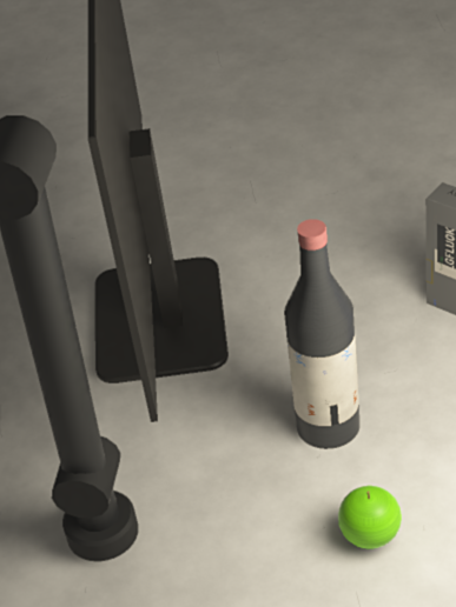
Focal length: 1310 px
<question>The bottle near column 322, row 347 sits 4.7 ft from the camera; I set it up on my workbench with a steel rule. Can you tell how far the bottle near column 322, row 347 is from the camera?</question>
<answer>4.7 ft</answer>
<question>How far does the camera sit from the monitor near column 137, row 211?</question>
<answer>5.1 ft</answer>
